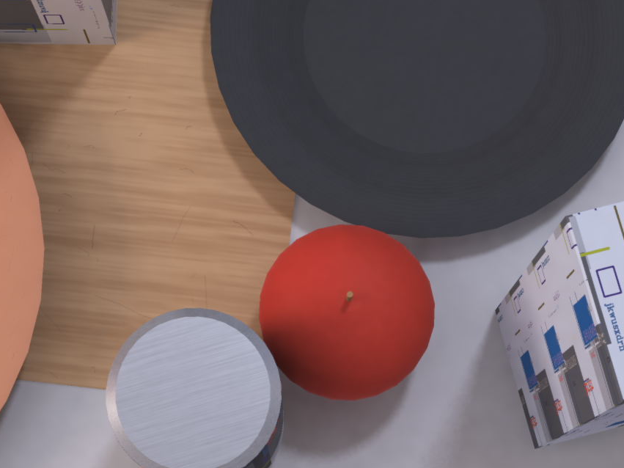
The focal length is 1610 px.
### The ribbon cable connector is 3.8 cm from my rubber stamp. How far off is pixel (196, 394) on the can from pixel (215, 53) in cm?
19.8 cm

